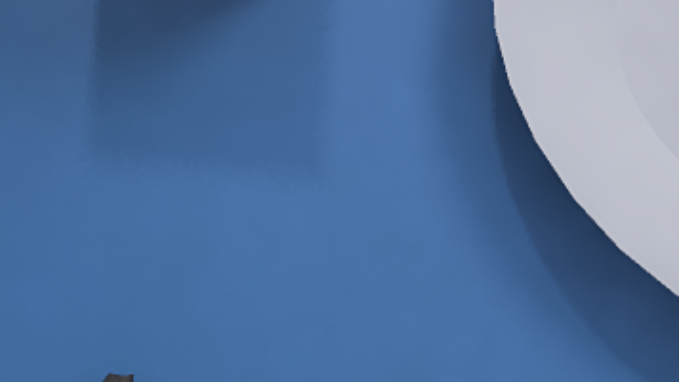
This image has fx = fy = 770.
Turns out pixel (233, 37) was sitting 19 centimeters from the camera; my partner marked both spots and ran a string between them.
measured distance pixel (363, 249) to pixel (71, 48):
8.3 centimeters
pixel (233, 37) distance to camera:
19 centimeters
